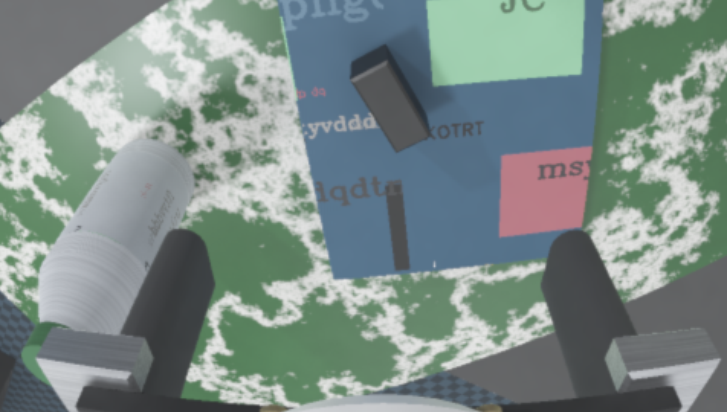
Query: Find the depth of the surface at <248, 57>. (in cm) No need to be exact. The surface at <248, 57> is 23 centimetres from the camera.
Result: It's 23 centimetres.
